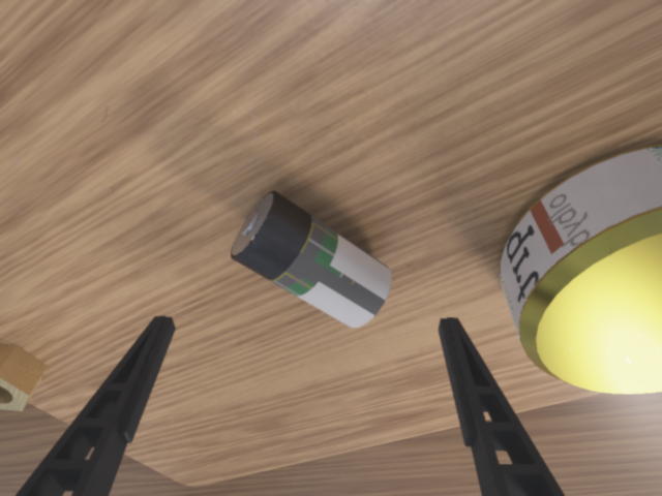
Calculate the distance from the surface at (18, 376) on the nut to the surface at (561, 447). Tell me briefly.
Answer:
291 mm
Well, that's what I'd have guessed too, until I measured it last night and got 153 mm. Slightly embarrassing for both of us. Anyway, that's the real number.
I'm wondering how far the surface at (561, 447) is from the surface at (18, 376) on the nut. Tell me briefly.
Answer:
According to the information above, 153 mm.
